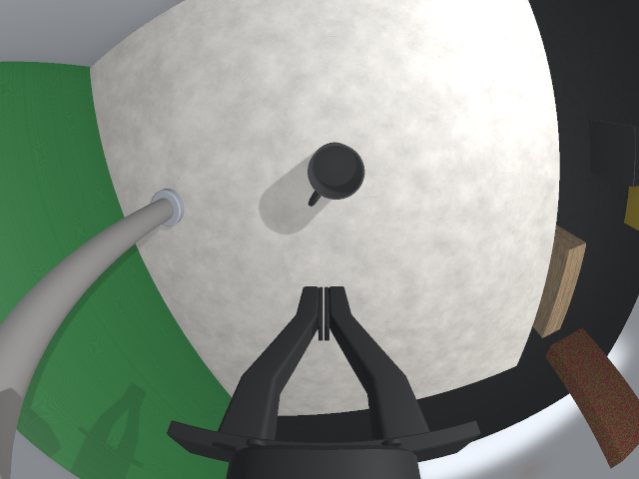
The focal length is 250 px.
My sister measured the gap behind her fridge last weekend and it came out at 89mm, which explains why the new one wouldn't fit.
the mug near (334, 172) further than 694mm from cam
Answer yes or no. no
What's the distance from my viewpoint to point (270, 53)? ~396mm
